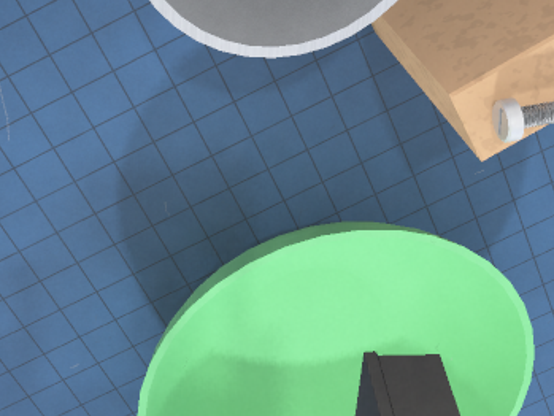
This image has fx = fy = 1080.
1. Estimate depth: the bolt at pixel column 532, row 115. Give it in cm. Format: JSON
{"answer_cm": 29}
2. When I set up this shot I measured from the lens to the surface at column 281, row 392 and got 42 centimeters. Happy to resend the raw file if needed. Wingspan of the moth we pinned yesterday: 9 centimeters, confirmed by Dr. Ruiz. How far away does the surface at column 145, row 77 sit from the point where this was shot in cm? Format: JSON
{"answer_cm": 33.9}
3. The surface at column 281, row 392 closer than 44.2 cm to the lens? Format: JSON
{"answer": true}
